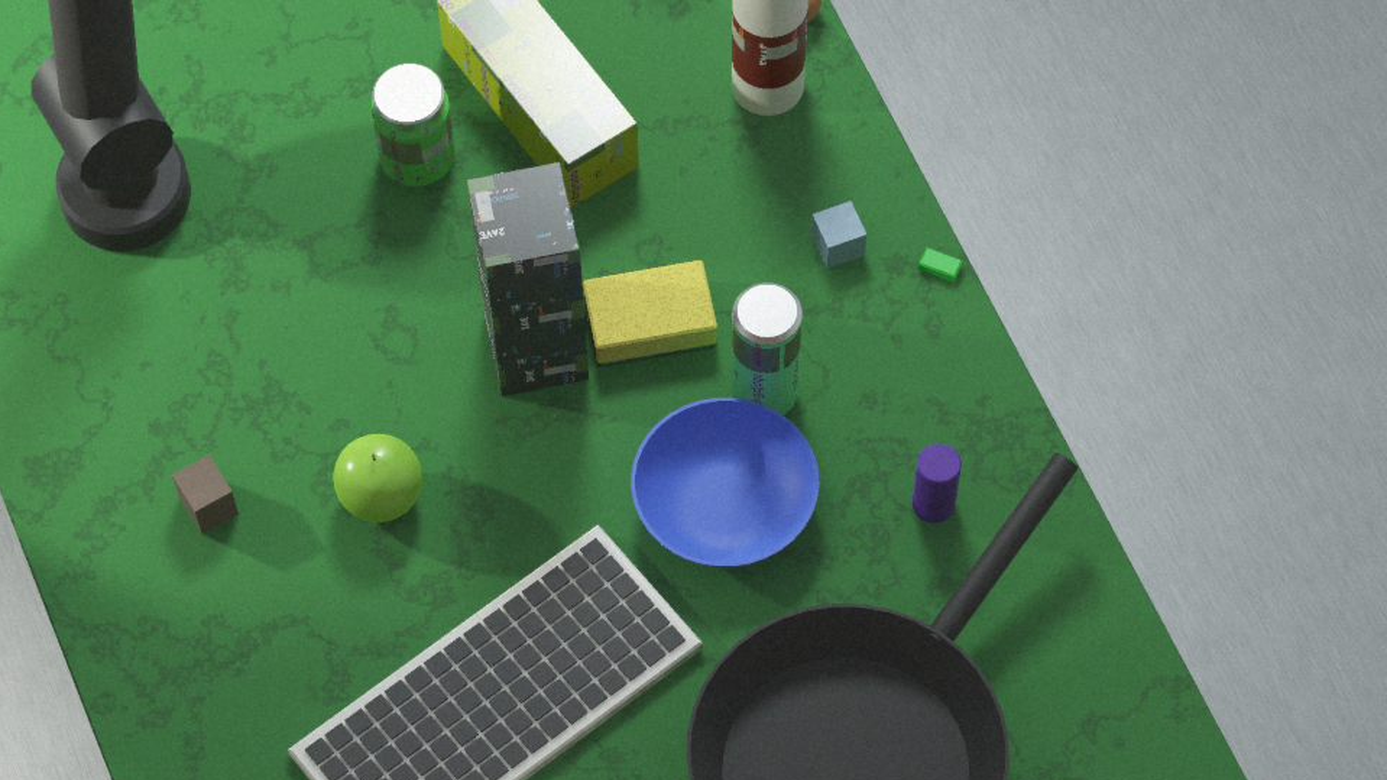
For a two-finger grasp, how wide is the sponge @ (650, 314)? 0.3 feet.
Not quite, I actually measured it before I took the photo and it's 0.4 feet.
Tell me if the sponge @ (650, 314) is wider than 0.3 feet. Yes.
